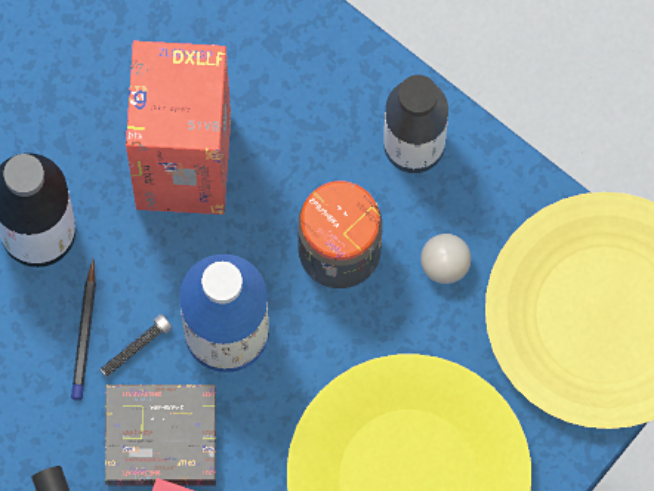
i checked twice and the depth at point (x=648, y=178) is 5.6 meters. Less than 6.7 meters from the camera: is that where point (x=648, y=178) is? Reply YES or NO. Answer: YES
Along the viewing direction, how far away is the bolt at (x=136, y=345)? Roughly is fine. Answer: 4.5 meters
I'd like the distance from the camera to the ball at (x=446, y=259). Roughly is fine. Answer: 4.5 meters
